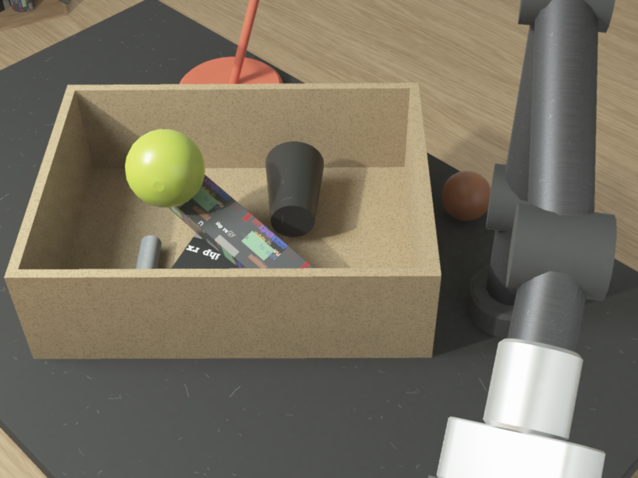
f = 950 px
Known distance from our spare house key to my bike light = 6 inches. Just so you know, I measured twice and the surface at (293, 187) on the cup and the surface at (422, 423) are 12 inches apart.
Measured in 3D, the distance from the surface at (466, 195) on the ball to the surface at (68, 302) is 18 inches.
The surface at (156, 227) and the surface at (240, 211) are 5 inches apart.
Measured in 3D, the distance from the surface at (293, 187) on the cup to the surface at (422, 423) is 12 inches.
